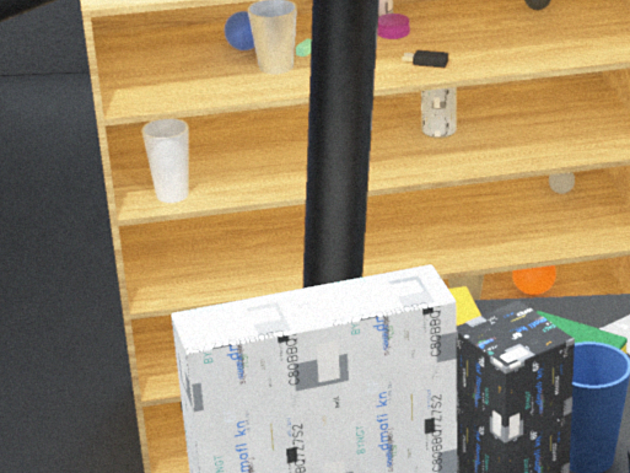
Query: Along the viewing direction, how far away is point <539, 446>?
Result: 4.5ft
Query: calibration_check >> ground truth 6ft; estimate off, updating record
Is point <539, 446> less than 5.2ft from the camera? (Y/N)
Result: N
